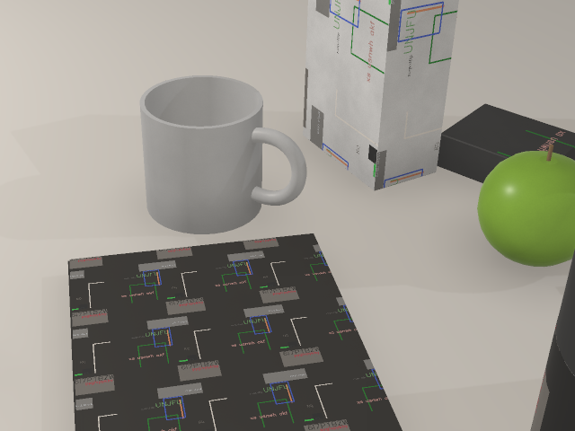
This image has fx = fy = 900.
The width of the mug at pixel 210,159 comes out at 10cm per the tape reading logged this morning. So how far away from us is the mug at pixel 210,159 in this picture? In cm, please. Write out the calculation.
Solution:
Actual span = 10.0 cm (as stated)
Opposite edges: (144, 158), (298, 148)
Span in the image = √((298 − 144)² + (158 − 148)²) = 154 px
Depth = focal length × actual span / span in the image = 900 × 10.0 / 154 = 58.4 cm
